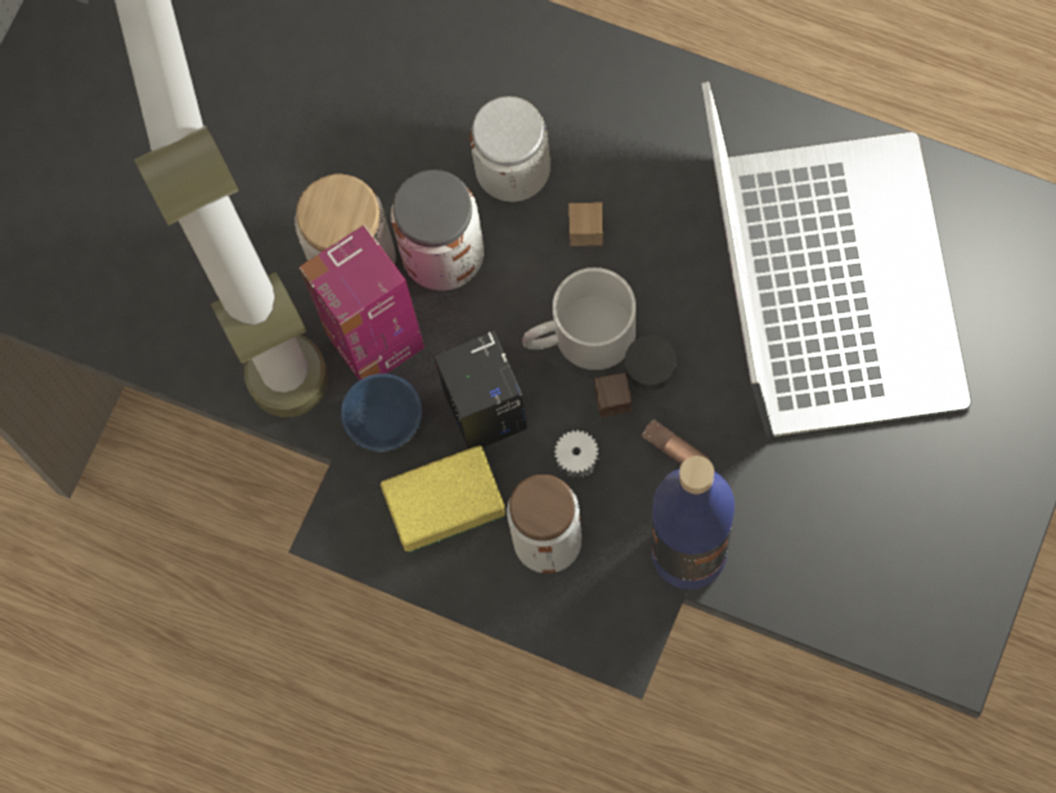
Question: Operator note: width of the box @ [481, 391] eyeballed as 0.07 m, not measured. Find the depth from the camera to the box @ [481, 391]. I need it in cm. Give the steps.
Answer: Actual size ≈ 6.9 cm
Edge pixels: (449, 405), (514, 378)
Apparent size = √((514 − 449)² + (405 − 378)²) = 70 px
Focal length ≈ 2220 px
Distance = focal length × actual size / apparent size = 2220 × 6.9 / 70 = 218.8 cm
